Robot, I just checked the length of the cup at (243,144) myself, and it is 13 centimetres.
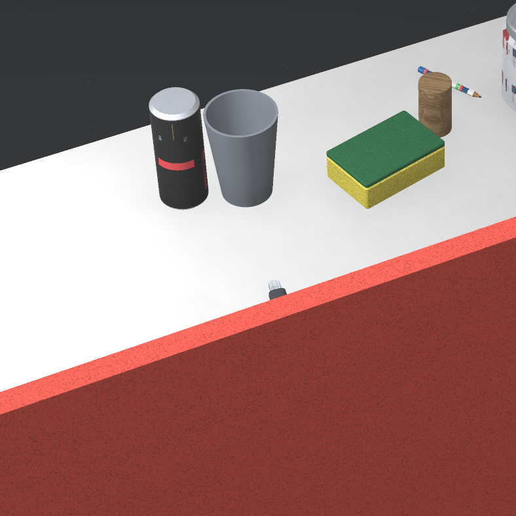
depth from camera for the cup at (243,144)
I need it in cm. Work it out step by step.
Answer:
Real span = 13.0 cm, as given
Edge pixels: (234, 205), (242, 89)
Span in the image = sqrt((242 - 234)**2 + (205 - 89)**2) = 116 px
Focal length ~ 2210 px
Depth = focal length * real span / span in the image = 2210 * 13.0 / 116 = 247.7 cm
